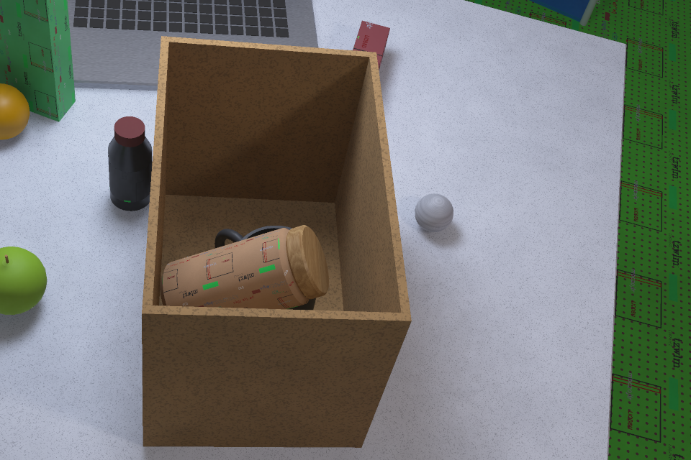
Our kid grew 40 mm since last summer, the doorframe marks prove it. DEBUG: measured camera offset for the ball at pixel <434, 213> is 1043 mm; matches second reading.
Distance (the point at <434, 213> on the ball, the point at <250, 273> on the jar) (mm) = 304
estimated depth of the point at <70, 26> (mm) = 1167
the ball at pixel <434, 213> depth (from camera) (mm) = 1043
